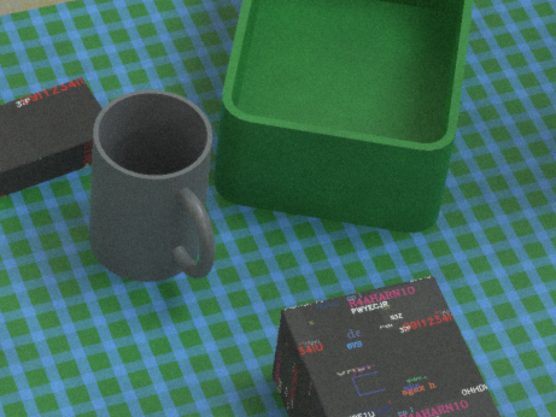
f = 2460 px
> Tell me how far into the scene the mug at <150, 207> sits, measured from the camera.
about 1.53 meters
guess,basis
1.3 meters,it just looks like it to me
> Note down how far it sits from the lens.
about 1.53 meters
